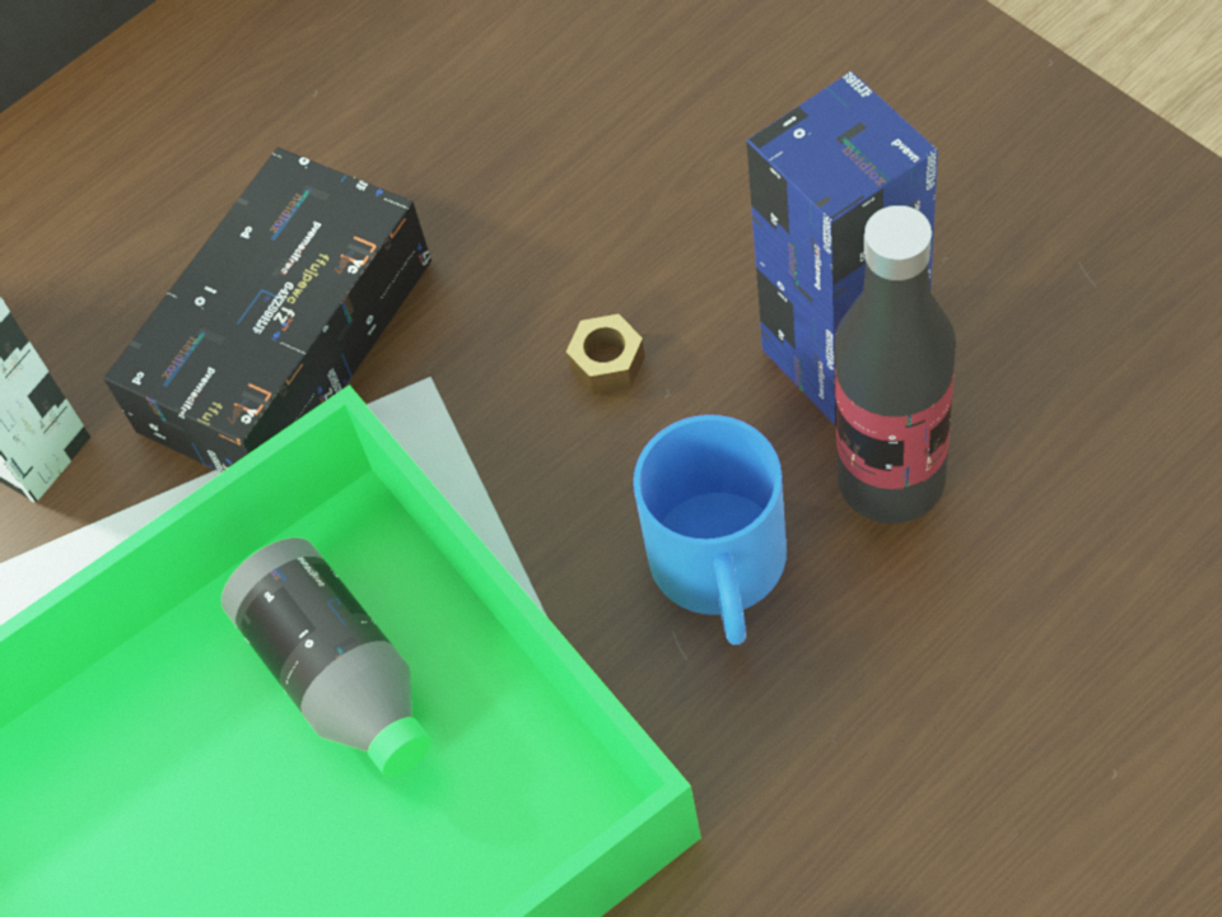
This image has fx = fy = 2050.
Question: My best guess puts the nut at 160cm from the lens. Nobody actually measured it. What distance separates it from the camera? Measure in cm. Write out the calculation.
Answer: Real span ≈ 4.3 cm
Opposite edges: (569, 360), (643, 347)
Apparent span = √((643 - 569)² + (360 - 347)²) = 75 px
Distance from the camera = focal length · real span / apparent span = 2050 · 4.3 / 75 = 117.5 cm
